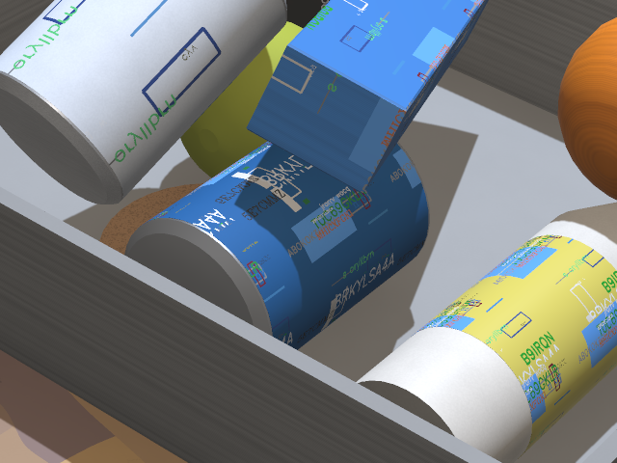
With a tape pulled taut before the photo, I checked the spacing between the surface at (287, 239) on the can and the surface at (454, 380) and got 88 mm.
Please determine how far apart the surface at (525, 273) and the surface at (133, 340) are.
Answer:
I get 150 mm.
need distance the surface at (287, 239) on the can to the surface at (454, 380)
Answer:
It comes to 88 mm.
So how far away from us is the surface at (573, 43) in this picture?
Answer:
948 mm.
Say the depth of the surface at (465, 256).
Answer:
The camera is 883 mm from the surface at (465, 256).
